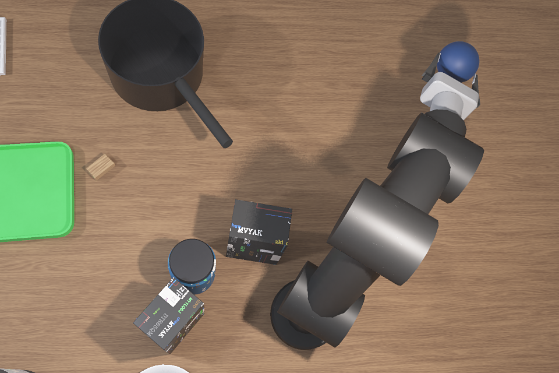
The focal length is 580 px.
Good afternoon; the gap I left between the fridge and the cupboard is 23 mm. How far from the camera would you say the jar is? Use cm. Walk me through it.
Real size ≈ 8.8 cm
Opposite edges: (172, 249), (214, 279)
Apparent size = √((214 - 172)² + (279 - 249)²) = 52 px
Depth = focal length × real size / apparent size = 580 × 8.8 / 52 = 98.2 cm
